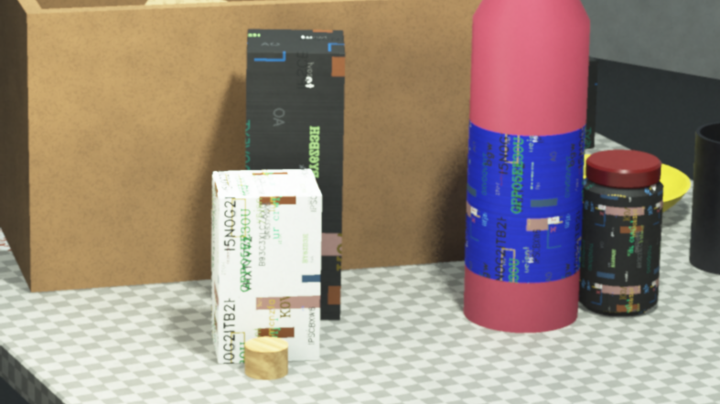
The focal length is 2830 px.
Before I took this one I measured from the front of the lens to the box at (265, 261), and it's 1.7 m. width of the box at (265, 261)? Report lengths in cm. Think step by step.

Distance = 170.0 cm (from the question)
Edge pixels: (211, 266), (319, 267)
Span in pixels = sqrt((319 - 211)^2 + (267 - 266)^2) = 108 px
Actual span = distance * span in pixels / focal length = 170.0 * 108 / 2830 = 6.5 cm
